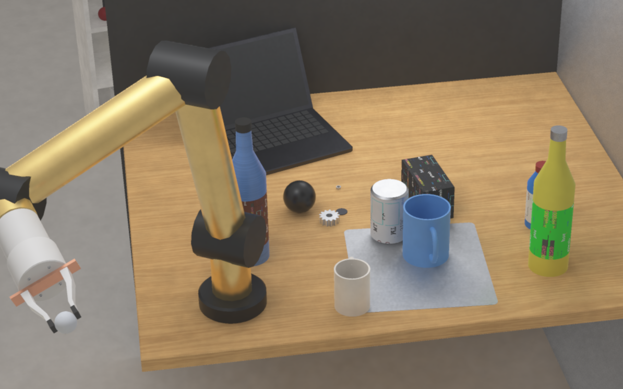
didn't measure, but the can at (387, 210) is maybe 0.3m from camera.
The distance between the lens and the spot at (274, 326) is 2.7m.
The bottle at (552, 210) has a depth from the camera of 2.7m.
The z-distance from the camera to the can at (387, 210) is 2.8m.
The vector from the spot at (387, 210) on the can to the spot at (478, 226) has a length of 0.2m.
